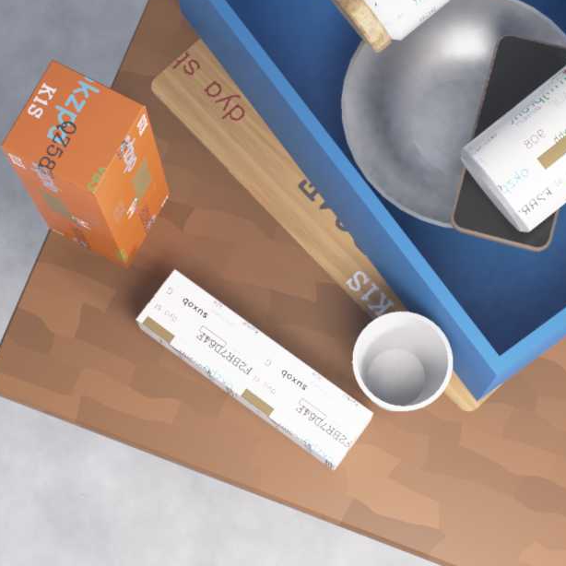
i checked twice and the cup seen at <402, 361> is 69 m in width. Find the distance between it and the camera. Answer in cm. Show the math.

69 m can't be right, so I'll go by the picture.
True size ≈ 6.9 cm
Opposite edges: (353, 361), (452, 361)
Size in the image = 452 - 353 = 99 px
Focal length ≈ 1600 px
Depth = focal length · true size / size in the image = 1600 · 6.9 / 99 = 111.5 cm
